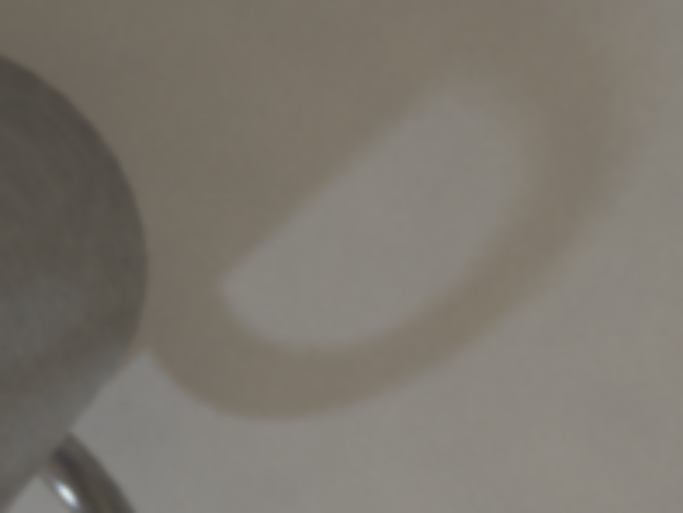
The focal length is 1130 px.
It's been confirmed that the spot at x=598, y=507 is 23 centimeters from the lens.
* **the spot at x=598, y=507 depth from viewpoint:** 23 centimeters.
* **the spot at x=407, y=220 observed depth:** 22 centimeters.
